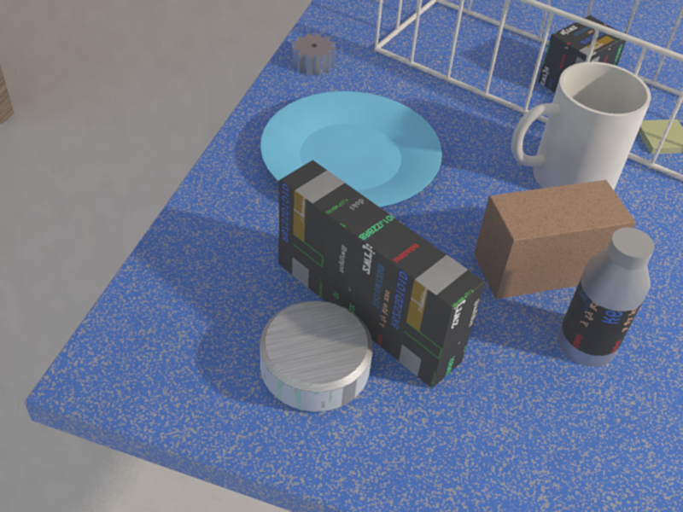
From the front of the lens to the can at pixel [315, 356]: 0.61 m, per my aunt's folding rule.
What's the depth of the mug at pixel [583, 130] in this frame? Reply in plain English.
The z-distance from the camera to the mug at pixel [583, 130] is 0.735 m.
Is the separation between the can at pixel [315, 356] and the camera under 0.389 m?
no
